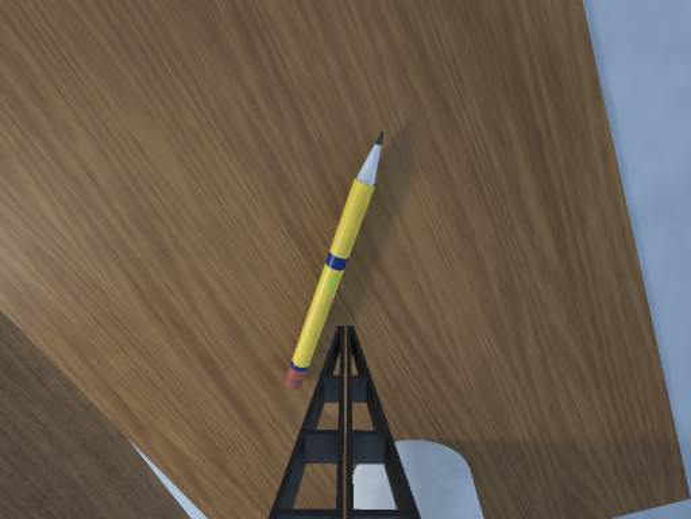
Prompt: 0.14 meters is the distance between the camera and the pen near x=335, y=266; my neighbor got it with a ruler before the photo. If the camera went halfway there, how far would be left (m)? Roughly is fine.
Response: 0.07 meters.

